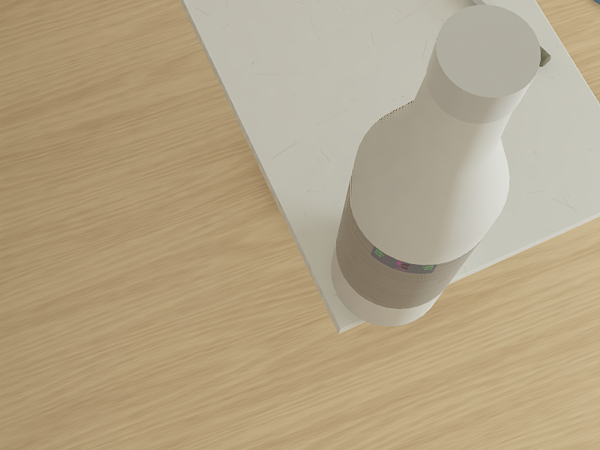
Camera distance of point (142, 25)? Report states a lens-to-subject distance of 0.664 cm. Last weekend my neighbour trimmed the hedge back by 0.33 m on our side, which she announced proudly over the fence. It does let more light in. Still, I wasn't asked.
Roughly 0.664 m. The 0.664 cm figure must have the wrong number or unit.
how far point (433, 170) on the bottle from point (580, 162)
0.226 m
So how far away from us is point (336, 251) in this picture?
0.43 m
